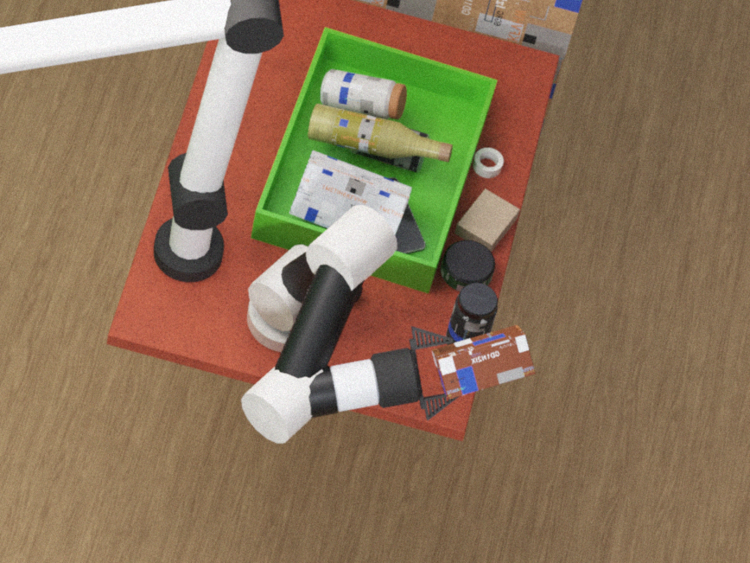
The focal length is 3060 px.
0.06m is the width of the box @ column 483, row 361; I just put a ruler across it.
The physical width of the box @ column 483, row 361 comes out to 0.06m.
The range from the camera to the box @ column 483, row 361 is 3.38m.
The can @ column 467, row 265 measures 0.06m across.
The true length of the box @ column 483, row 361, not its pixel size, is 0.1m.
